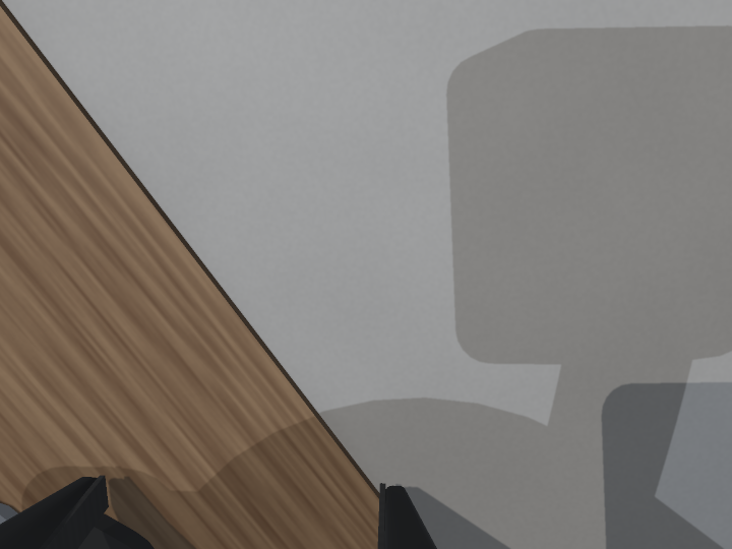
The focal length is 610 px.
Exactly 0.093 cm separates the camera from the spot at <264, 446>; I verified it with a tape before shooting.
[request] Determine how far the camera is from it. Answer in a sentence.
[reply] I think there's been a mix-up: it looks like 0.093 m, not 0.093 cm.
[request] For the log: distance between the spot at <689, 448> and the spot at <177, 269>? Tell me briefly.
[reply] Estimated: 0.08 m.
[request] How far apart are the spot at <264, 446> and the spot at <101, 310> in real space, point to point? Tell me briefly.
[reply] ~0.032 m
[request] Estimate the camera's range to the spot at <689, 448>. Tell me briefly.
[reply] 0.09 m from the camera.
